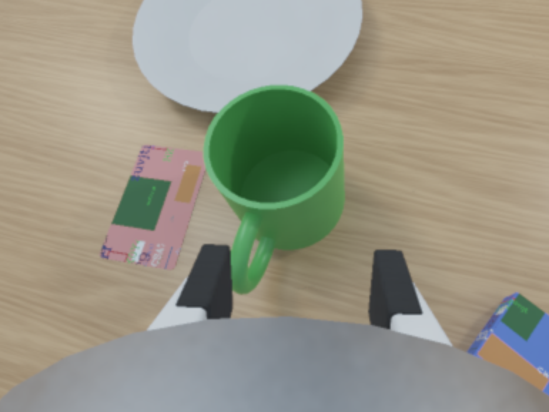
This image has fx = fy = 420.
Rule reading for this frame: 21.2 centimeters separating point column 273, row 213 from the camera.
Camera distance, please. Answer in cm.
21.2 centimeters
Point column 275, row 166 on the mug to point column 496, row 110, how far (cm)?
approximately 16.4 centimeters
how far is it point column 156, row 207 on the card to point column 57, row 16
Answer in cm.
approximately 22.8 centimeters
